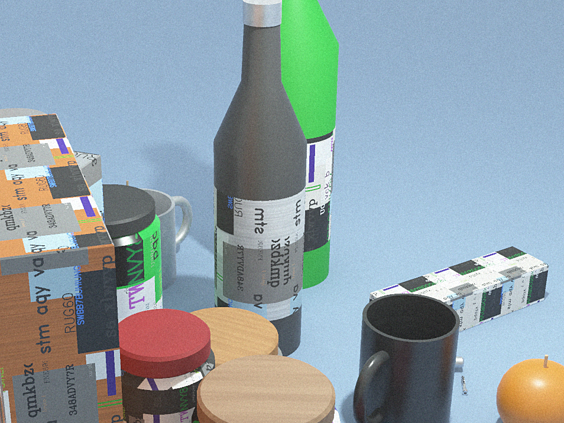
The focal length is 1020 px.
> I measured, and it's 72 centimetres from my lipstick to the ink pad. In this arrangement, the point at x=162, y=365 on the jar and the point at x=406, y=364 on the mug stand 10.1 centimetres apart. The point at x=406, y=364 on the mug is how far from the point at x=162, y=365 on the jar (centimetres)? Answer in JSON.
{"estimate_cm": 10.1}
